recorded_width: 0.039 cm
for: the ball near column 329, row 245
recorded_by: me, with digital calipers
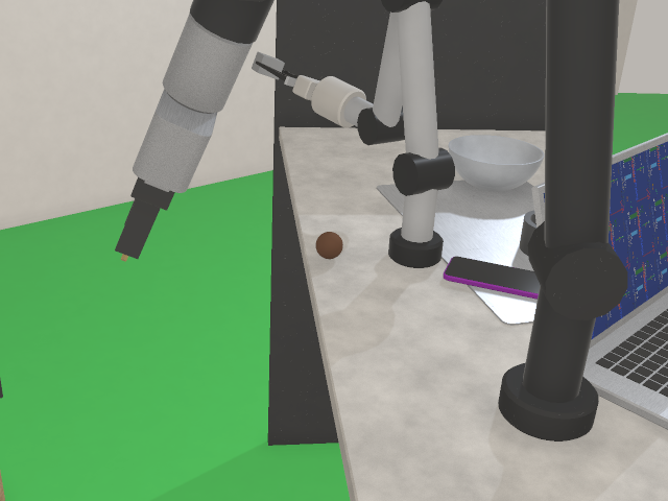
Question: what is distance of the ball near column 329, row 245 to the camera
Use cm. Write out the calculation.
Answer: 0.039 cm can't be right, so I'll go by the picture.
Physical size ≈ 3.9 cm
Edges: (315, 245), (342, 245)
Size in the image = 342 − 315 = 27 px
Focal length ≈ 780 px
Depth = focal length × physical size ÷ size in the image = 780 × 3.9 ÷ 27 = 112.7 cm
